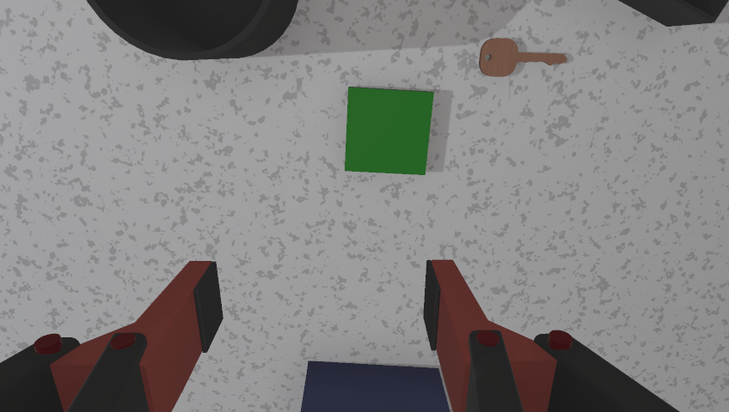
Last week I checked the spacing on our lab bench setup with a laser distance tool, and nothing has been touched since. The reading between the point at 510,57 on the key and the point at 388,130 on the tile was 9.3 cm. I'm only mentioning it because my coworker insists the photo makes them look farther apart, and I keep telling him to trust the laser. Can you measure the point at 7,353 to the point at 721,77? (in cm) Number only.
57.9
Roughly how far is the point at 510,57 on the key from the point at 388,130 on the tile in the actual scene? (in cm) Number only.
9.3
